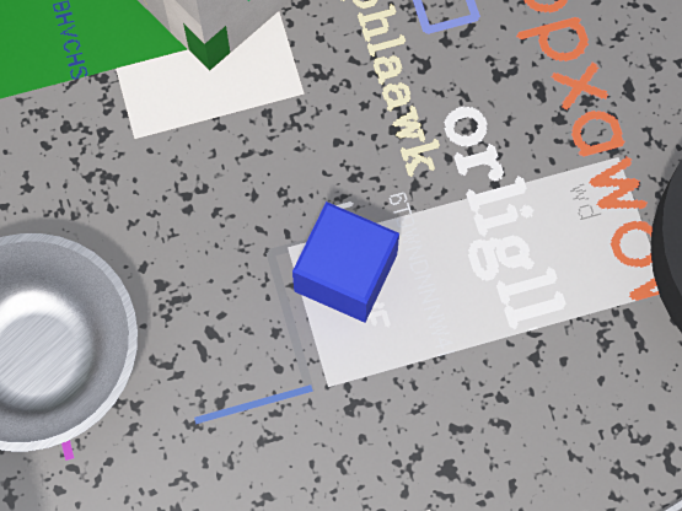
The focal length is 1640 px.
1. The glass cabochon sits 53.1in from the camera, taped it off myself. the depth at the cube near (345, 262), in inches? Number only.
22.6
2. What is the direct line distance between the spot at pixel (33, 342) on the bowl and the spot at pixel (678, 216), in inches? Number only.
9.2
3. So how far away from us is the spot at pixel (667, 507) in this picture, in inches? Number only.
22.5
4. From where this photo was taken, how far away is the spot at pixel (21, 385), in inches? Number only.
23
